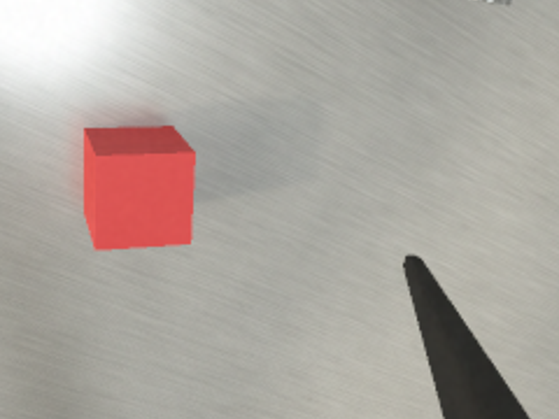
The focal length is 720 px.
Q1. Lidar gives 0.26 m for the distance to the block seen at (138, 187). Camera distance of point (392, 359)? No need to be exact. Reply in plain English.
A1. Point (392, 359) is at a depth of 0.38 m.

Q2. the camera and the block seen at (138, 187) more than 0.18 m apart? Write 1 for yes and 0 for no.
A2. 1

